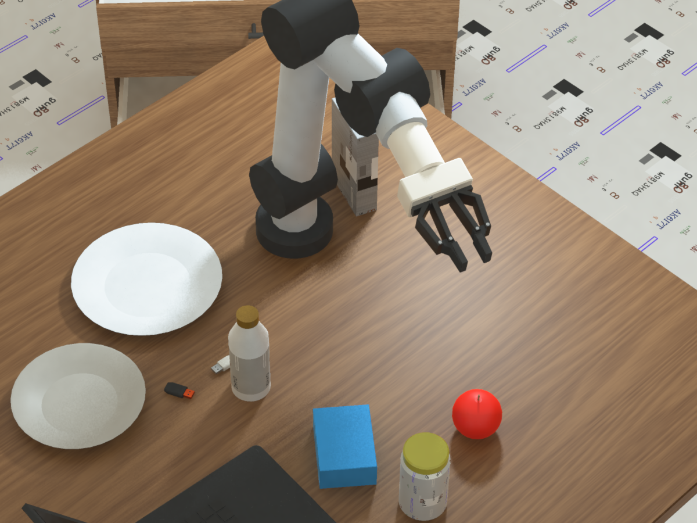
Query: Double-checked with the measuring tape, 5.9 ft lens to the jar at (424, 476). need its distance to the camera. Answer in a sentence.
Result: The z-distance from the camera to the jar at (424, 476) is 5.9 ft.
